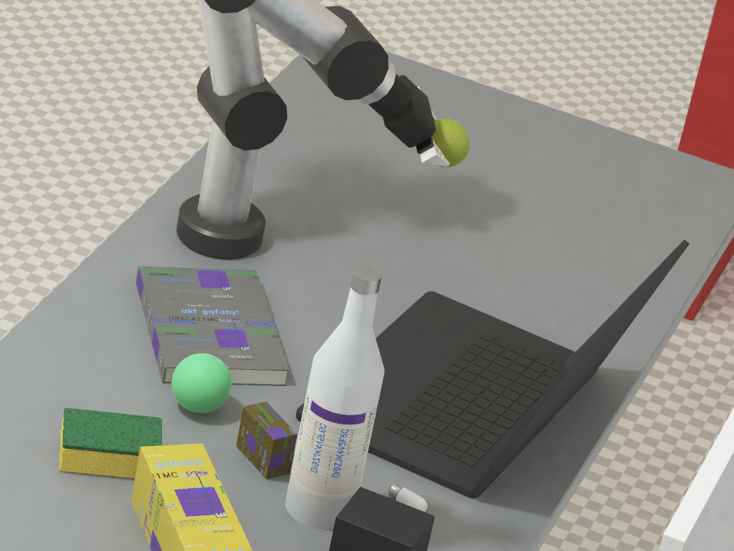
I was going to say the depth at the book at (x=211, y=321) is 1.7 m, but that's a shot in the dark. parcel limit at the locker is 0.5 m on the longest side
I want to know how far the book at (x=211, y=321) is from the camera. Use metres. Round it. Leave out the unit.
3.4
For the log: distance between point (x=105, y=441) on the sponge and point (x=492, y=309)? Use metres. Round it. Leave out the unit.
0.6
